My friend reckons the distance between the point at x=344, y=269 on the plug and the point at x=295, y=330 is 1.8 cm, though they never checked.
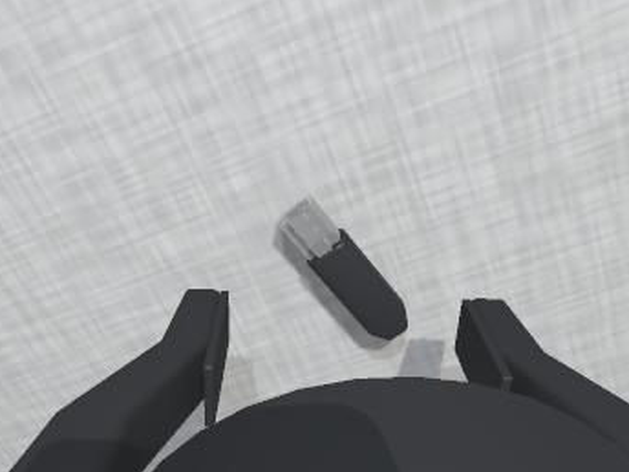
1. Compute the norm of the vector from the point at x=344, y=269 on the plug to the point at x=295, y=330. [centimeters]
Approximately 3.5 cm
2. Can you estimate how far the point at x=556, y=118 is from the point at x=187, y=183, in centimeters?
Approximately 10.7 cm
